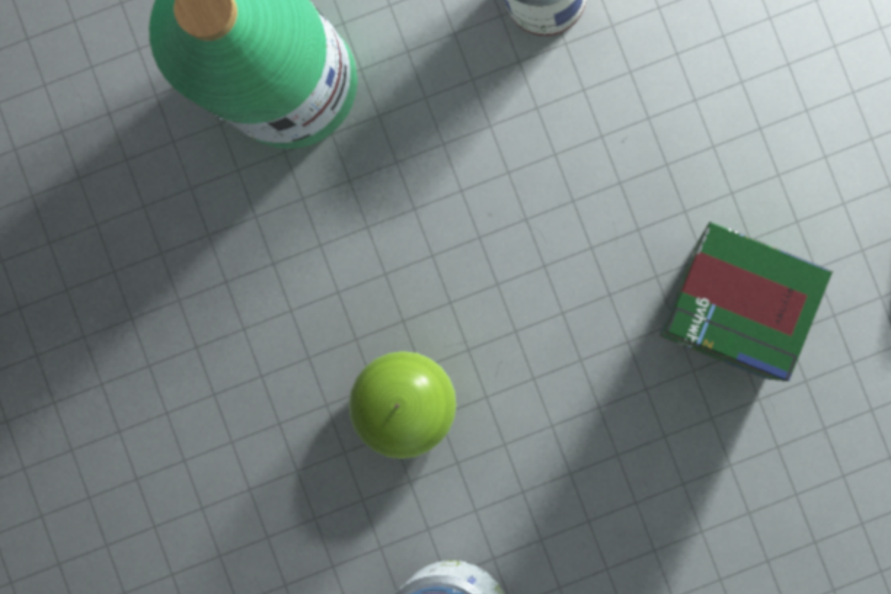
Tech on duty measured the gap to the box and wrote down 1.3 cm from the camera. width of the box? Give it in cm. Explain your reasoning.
1.3 cm can't be right, so I'll go by the picture.
Distance ~ 128.2 cm
Endpoints: (684, 278), (808, 328)
Span in pixels = sqrt((808 - 684)**2 + (328 - 278)**2) = 134 px
Focal length ~ 2330 px
Real span = distance * span in pixels / focal length = 128.2 * 134 / 2330 = 7.4 cm
